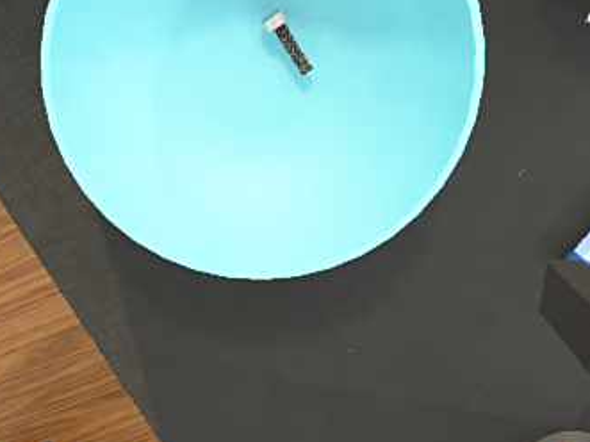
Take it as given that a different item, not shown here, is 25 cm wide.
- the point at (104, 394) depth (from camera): 139 cm
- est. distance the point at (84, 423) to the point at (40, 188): 128 cm
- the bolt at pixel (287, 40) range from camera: 26 cm
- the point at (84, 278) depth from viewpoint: 31 cm
